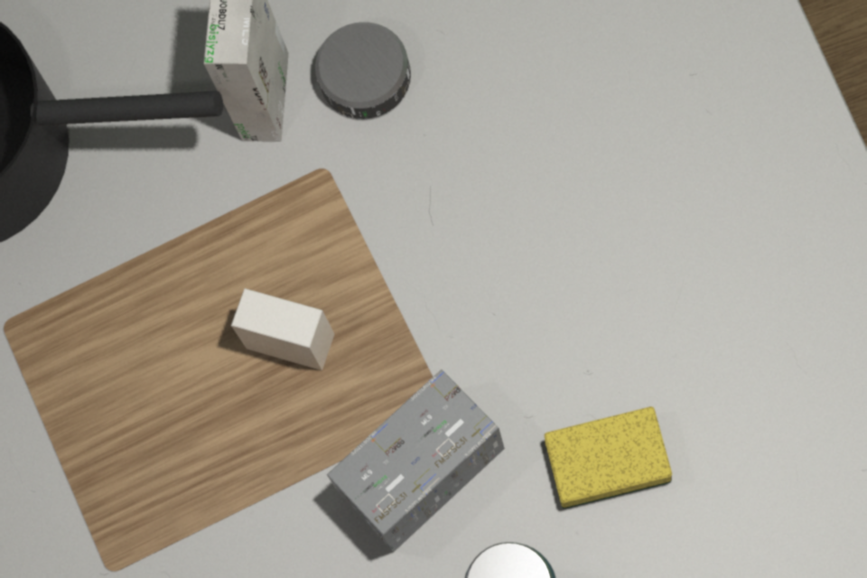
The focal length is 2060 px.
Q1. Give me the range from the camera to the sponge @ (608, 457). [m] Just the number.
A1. 1.74

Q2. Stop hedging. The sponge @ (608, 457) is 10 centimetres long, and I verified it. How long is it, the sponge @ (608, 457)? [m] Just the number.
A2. 0.1

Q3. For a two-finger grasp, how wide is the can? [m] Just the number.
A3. 0.09

